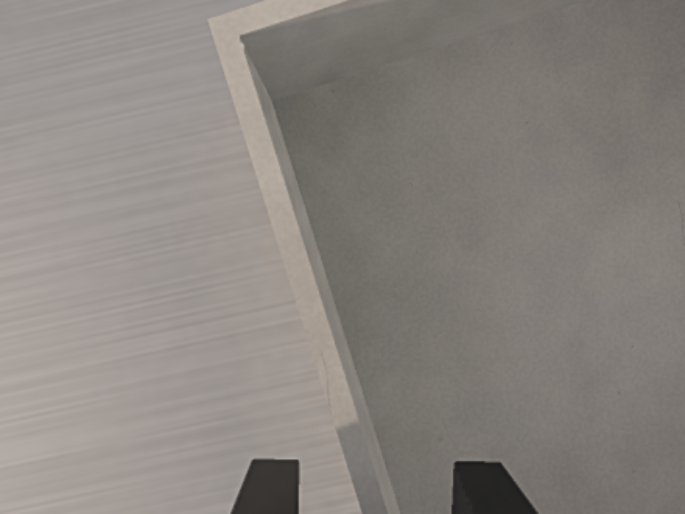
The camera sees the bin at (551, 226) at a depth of 7.9 inches.
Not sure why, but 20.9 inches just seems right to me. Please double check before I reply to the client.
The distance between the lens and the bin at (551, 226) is 7.9 inches.
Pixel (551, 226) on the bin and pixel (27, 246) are 4.4 inches apart.
